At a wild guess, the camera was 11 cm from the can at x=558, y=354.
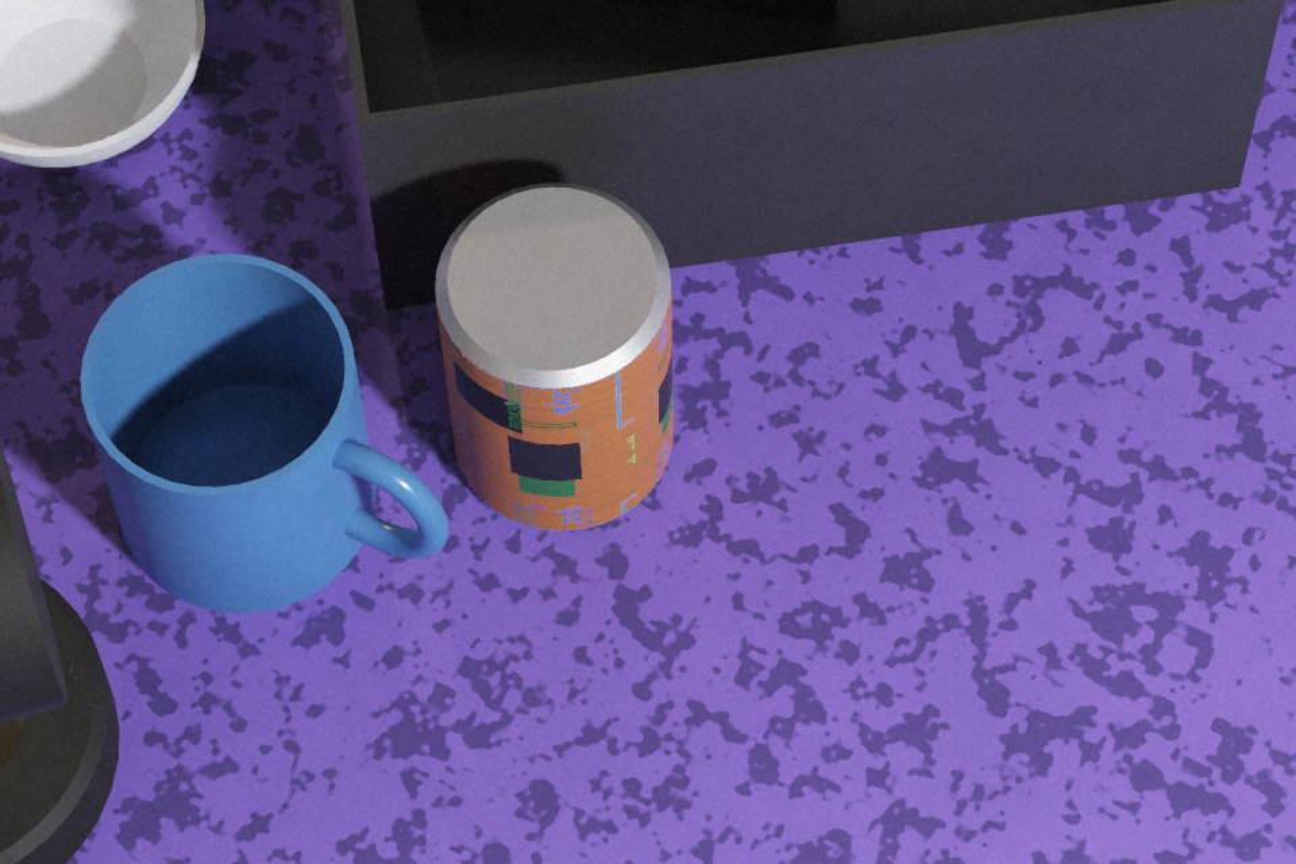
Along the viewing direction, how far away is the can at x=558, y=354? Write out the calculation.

Actual size: about 7.2 cm
Endpoints: (444, 360), (671, 352)
Size in pixels = sqrt((671 - 444)^2 + (360 - 352)^2) = 227 px
Focal length: about 3900 px
Depth = focal length * actual size / size in pixels = 3900 * 7.2 / 227 = 123.7 cm
